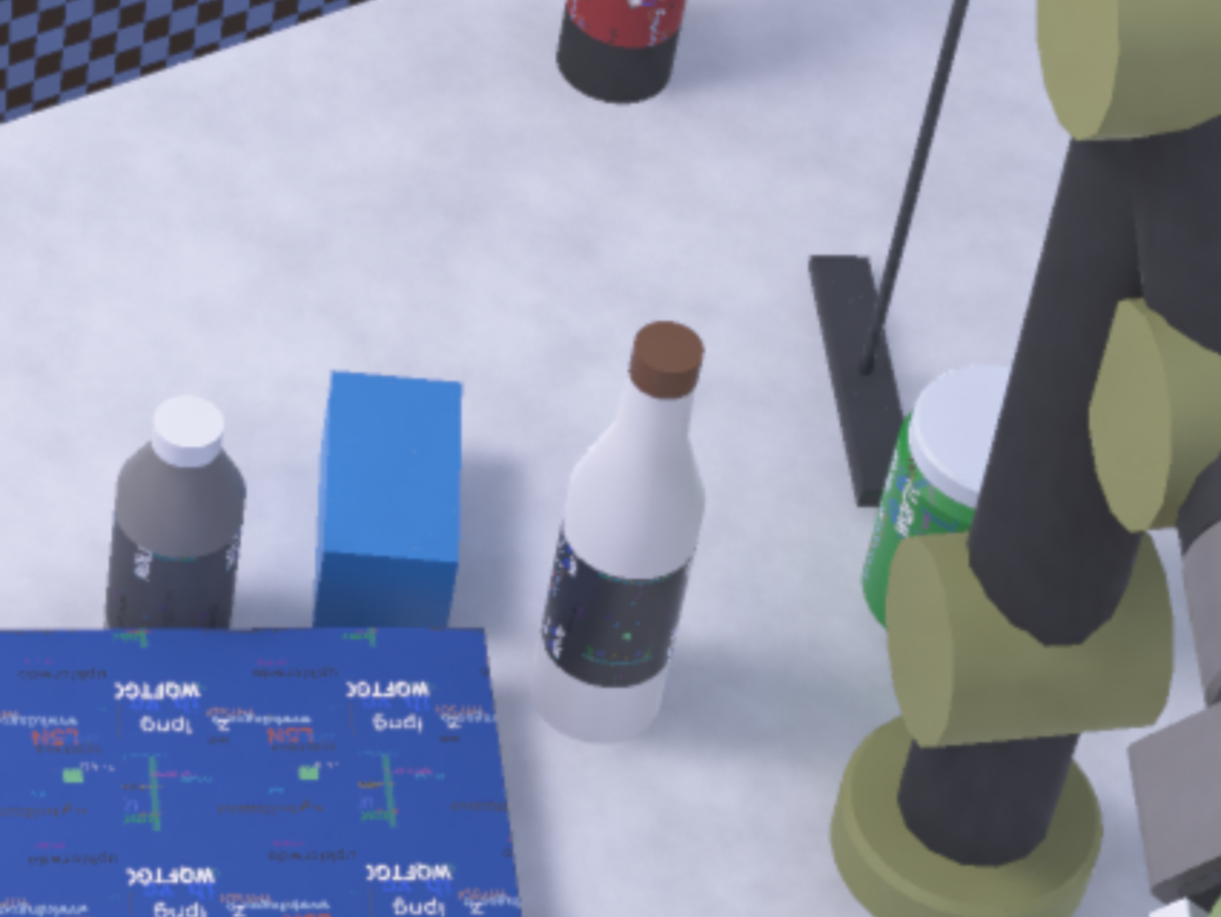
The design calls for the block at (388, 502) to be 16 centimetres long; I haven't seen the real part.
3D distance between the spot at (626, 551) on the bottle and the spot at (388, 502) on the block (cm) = 15
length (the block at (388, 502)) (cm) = 12
